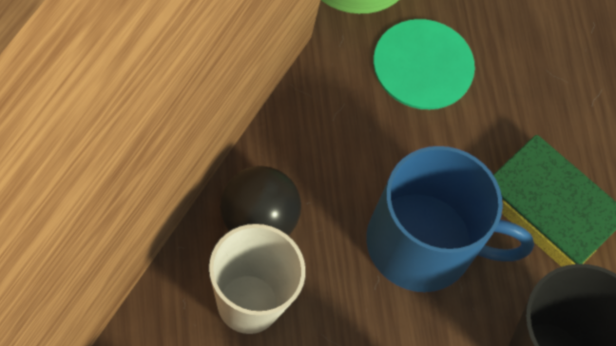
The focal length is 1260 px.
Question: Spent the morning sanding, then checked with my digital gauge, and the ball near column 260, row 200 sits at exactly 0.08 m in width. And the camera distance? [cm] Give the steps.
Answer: True size = 8.0 cm, as given
Opposite edges: (222, 197), (300, 202)
Apparent size = √((300 − 222)² + (202 − 197)²) = 78 px
Distance from the camera = focal length × true size / apparent size = 1260 × 8.0 / 78 = 129.2 cm
